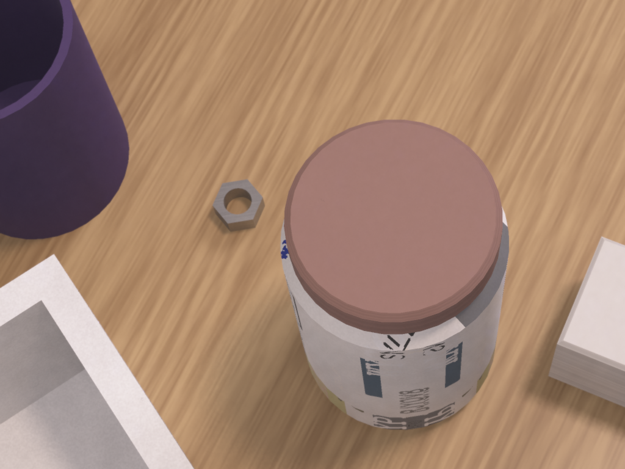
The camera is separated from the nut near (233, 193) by 547 mm.
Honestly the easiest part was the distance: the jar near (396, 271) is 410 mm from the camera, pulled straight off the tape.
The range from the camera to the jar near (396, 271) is 410 mm.
